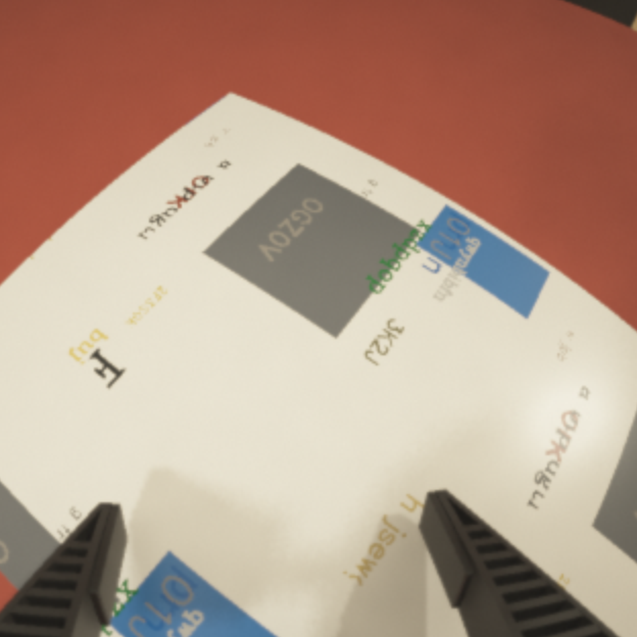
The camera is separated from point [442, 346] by 16.9 cm.
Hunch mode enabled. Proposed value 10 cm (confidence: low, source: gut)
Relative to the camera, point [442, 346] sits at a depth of 16.9 cm.
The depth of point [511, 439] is 15.4 cm.
